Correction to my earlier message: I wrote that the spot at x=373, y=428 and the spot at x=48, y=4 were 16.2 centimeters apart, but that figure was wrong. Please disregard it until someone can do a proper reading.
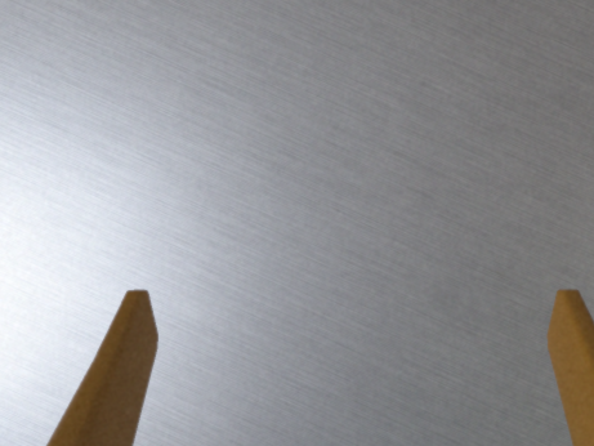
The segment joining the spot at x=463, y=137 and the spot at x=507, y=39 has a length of 3.4 centimeters.
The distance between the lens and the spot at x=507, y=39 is 23.2 centimeters.
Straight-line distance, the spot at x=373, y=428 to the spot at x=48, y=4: 17.9 centimeters.
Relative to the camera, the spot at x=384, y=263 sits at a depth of 24.3 centimeters.
